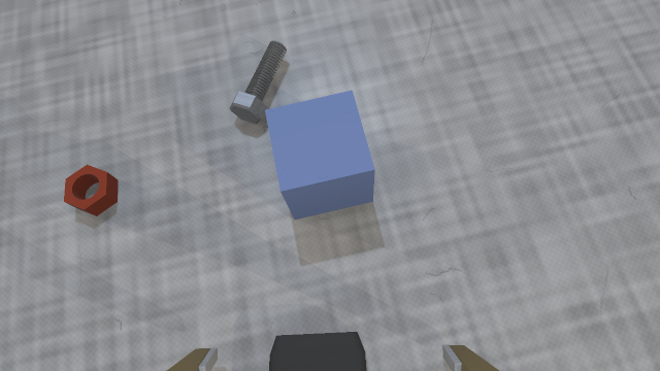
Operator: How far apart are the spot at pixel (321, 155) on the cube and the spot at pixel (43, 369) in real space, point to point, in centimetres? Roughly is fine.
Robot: 12 cm.
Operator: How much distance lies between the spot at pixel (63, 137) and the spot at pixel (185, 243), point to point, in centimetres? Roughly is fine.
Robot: 7 cm.
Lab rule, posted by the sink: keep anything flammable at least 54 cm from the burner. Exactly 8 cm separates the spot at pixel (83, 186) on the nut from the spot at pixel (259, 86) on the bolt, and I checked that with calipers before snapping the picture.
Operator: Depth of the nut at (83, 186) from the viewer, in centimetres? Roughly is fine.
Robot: 17 cm.
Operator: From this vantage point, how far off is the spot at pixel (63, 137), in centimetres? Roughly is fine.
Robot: 19 cm.
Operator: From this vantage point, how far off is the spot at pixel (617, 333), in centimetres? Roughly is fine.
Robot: 14 cm.
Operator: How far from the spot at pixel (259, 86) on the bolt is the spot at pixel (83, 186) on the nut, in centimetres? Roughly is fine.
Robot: 8 cm.
